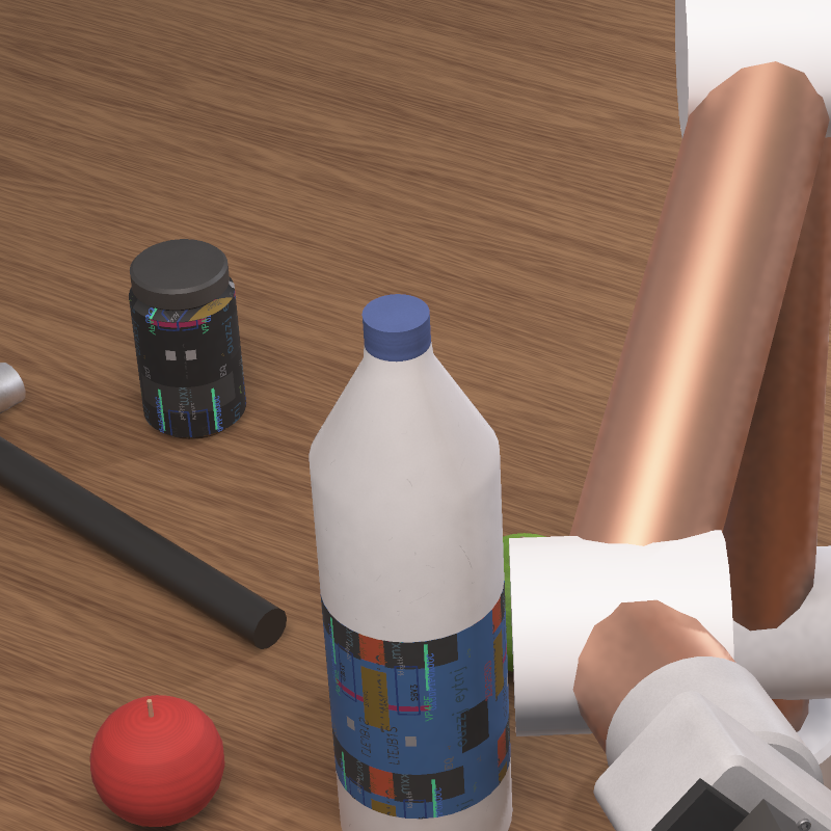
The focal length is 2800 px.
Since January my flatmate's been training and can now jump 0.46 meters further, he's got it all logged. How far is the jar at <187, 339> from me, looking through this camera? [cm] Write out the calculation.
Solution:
Real size: about 6.0 cm
Endpoints: (135, 345), (237, 332)
Size in the image = sqrt((237 - 135)^2 + (345 - 332)^2) = 103 px
Distance from the camera = focal length * real size / size in the image = 2800 * 6.0 / 103 = 163.1 cm
